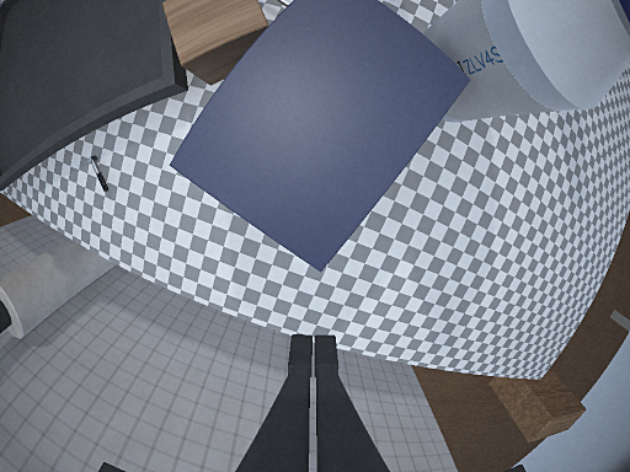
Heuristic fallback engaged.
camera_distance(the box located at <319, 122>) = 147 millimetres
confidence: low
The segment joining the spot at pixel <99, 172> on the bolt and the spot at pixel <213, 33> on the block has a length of 139 millimetres.
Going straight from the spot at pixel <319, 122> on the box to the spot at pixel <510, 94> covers 83 millimetres.
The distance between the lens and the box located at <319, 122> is 90 millimetres.
